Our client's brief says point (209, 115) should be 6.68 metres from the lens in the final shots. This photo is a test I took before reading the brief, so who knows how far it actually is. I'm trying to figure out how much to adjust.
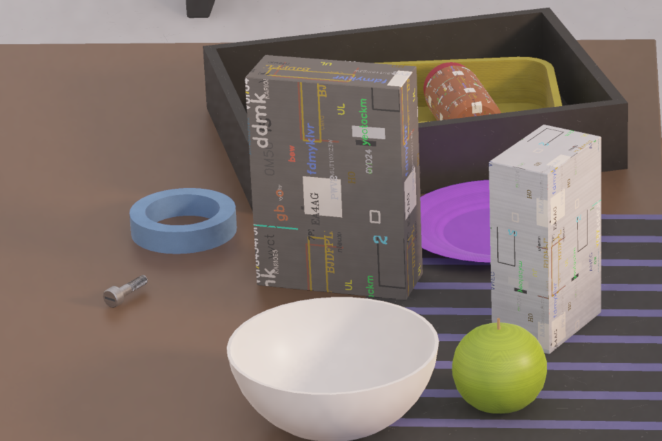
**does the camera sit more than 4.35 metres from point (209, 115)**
No

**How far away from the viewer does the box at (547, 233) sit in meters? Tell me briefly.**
Approximately 2.47 metres.

